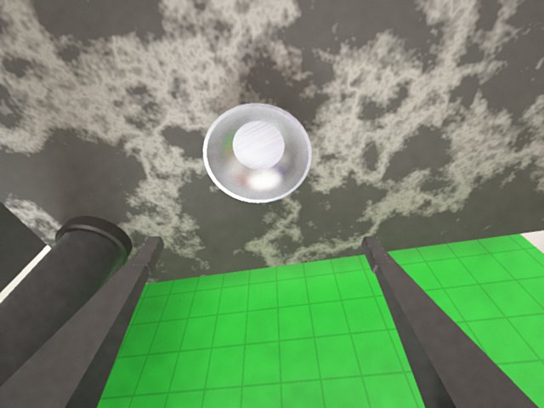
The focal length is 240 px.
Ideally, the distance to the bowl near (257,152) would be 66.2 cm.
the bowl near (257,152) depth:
26.4 cm
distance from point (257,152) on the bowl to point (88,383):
22.3 cm
